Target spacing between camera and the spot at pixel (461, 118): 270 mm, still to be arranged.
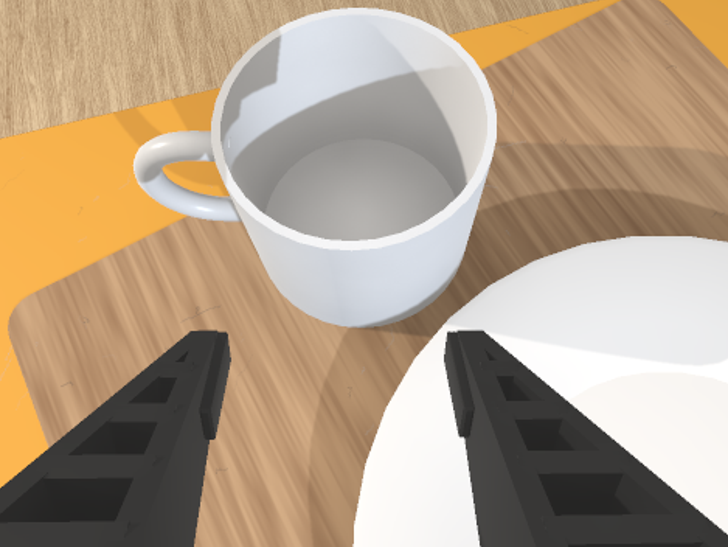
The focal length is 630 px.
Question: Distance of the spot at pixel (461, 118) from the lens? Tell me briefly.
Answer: 230 mm.

